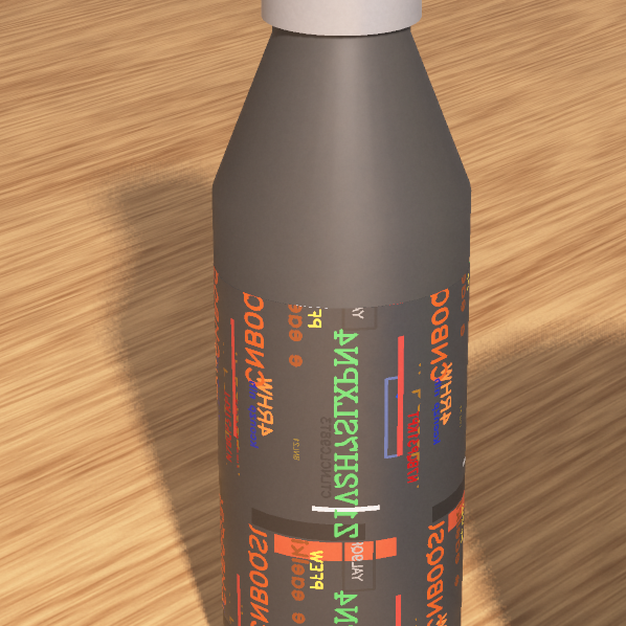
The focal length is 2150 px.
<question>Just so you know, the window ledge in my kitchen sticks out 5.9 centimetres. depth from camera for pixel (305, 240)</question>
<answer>Looks like 39.5 centimetres.</answer>
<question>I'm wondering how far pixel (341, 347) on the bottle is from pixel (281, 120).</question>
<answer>4.3 centimetres</answer>
